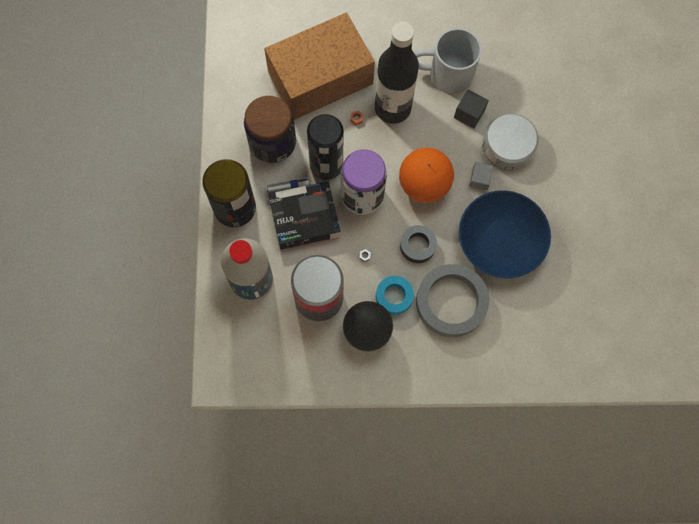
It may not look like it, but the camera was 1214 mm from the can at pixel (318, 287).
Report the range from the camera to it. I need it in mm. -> 1214 mm
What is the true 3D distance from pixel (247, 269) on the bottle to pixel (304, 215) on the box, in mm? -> 173 mm
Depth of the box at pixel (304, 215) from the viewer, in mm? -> 1331 mm
